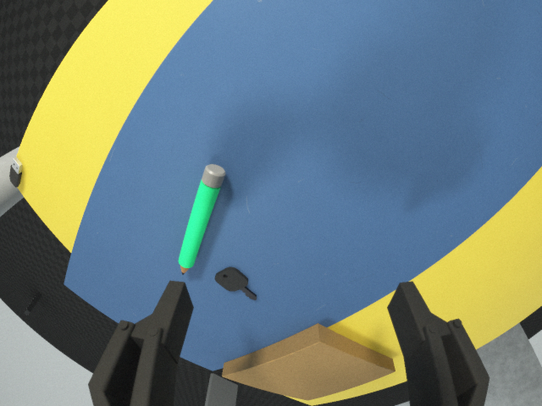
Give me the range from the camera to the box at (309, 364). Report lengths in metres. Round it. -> about 0.24 m
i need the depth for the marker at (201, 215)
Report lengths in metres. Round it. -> about 0.15 m
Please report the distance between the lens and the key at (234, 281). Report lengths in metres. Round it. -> about 0.19 m
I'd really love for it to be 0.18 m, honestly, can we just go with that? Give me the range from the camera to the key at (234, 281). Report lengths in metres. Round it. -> about 0.19 m
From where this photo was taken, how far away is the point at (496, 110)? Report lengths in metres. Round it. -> about 0.11 m
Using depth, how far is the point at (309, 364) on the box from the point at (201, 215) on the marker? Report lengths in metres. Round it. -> about 0.21 m
